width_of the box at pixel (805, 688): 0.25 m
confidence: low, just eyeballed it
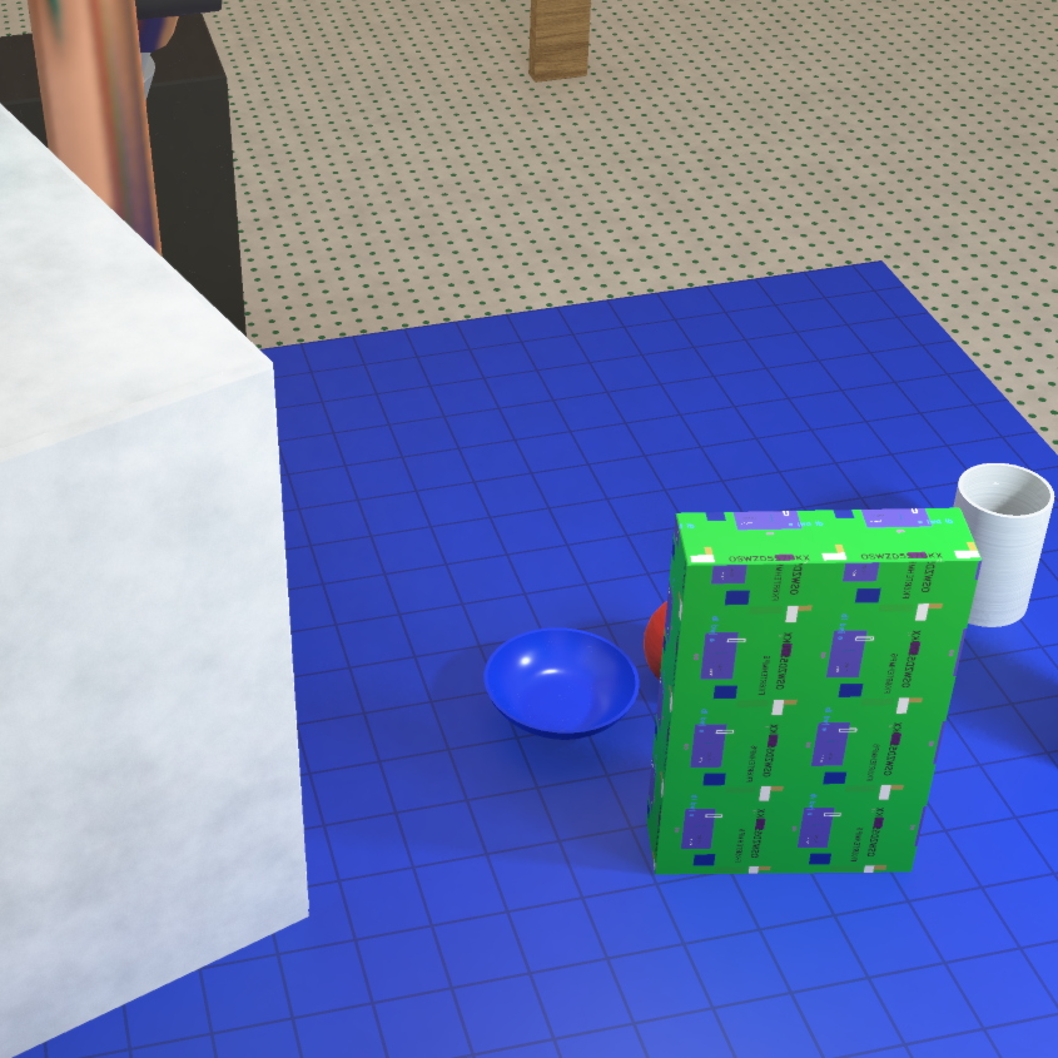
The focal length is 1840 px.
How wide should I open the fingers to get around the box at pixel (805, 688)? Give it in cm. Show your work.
Distance from the camera ≈ 121.5 cm
Edges: (659, 676), (947, 704)
Span in pixels = √((947 − 659)² + (704 − 676)²) = 289 px
True span = distance from the camera × span in pixels ÷ focal length = 121.5 × 289 ÷ 1840 = 19.1 cm
